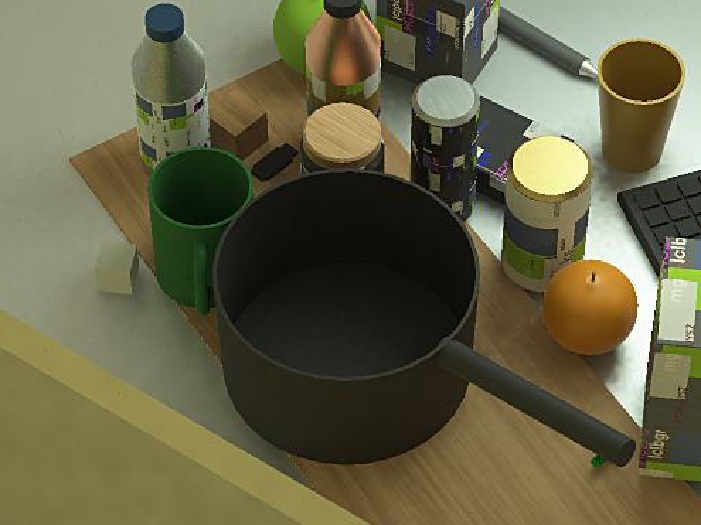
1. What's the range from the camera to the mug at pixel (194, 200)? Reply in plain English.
Estimated at 7 feet.
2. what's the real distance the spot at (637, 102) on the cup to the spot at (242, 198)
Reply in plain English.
Approximately 1 foot.
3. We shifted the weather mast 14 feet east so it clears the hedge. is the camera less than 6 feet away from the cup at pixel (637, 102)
No.
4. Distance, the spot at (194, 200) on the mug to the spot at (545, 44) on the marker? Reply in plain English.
approx 1 foot
